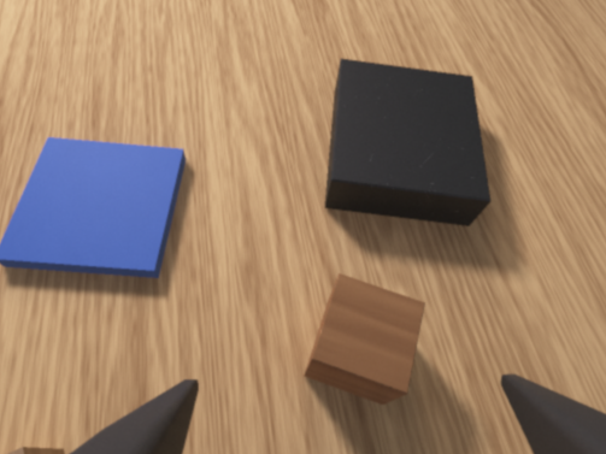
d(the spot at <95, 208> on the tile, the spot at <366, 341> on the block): 14 centimeters
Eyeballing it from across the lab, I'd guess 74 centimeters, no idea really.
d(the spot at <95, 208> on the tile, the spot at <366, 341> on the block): 14 centimeters
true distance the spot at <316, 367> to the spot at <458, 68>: 23 centimeters
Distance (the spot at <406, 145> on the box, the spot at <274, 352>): 12 centimeters
